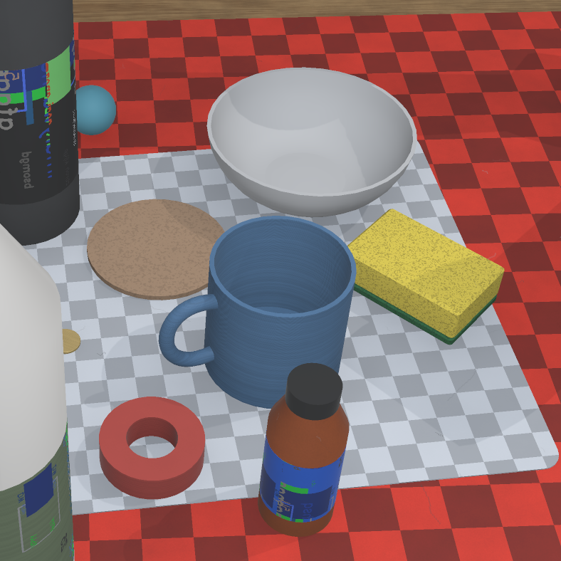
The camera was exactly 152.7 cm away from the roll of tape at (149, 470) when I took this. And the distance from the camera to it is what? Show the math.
Depth = 152.7 cm (from the question)
So the depth is 152.7 cm.
